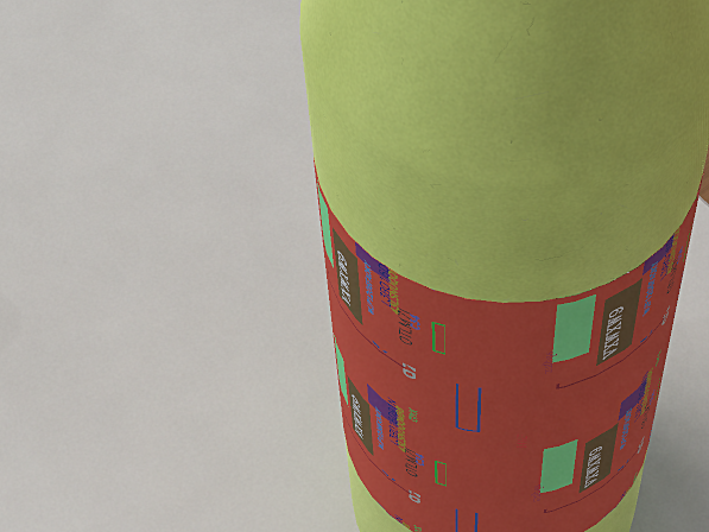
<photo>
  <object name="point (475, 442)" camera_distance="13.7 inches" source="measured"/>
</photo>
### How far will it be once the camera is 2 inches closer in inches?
11.7 inches

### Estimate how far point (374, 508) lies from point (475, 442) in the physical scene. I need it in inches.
Roughly 2.6 inches

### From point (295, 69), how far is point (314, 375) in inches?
Roughly 4.4 inches

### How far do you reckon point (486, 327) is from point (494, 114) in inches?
Roughly 2.2 inches

